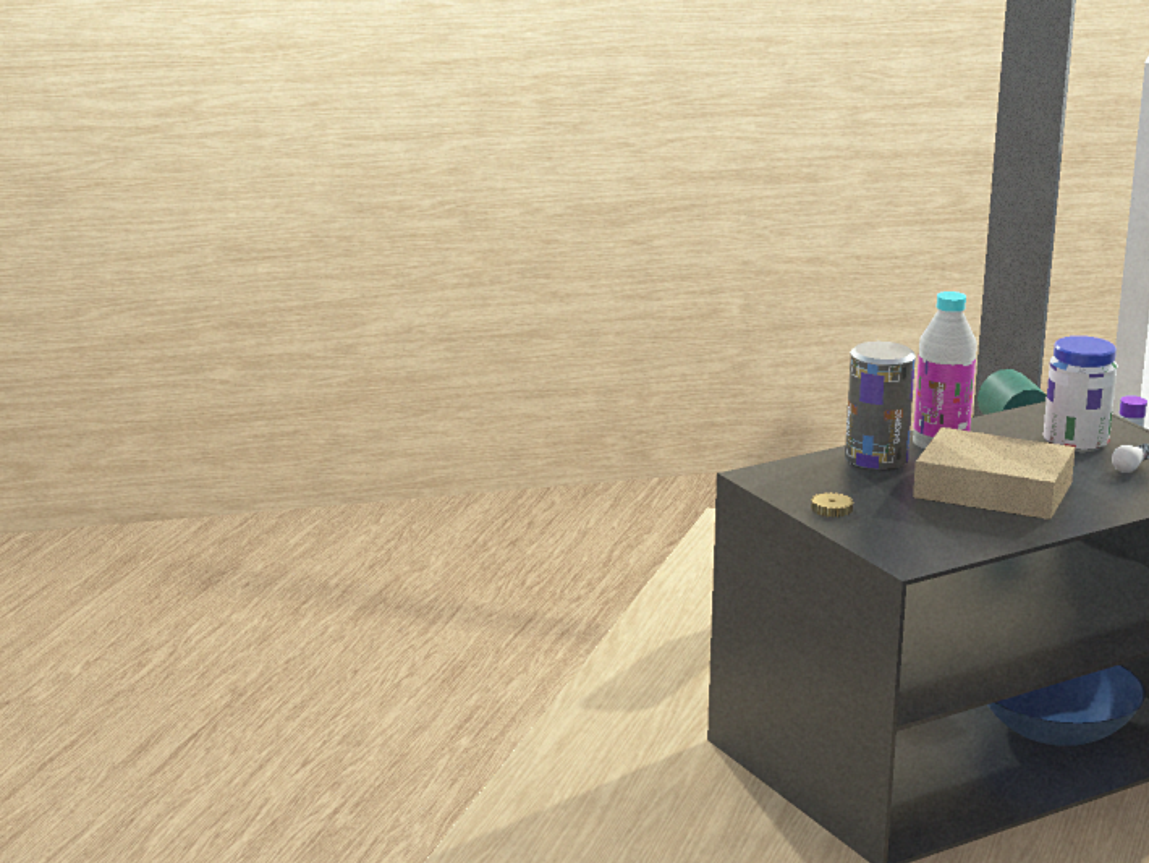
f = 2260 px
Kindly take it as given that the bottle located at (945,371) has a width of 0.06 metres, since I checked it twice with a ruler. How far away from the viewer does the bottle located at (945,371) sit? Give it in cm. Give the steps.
Actual span = 6.0 cm (given)
Opposite edges: (917, 368), (974, 372)
Apparent span = sqrt((974 - 917)**2 + (372 - 368)**2) = 57 px
Distance = focal length * actual span / apparent span = 2260 * 6.0 / 57 = 237.9 cm
